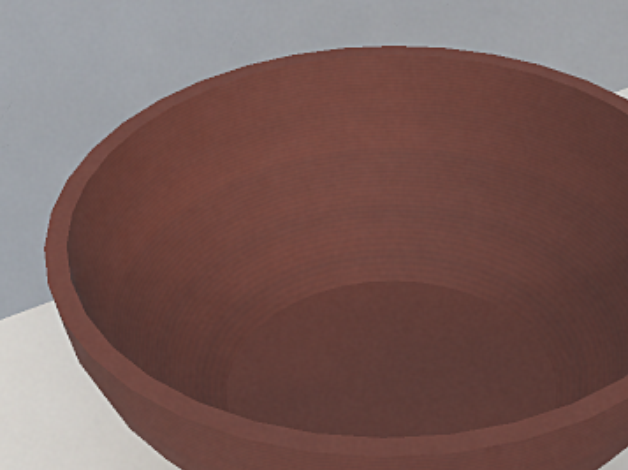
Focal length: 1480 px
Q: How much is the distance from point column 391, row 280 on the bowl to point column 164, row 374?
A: 4.6 centimeters
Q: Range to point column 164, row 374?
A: 21.7 centimeters
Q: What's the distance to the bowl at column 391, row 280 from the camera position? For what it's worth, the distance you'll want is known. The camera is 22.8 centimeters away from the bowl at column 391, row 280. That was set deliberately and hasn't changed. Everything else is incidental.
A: 22.8 centimeters
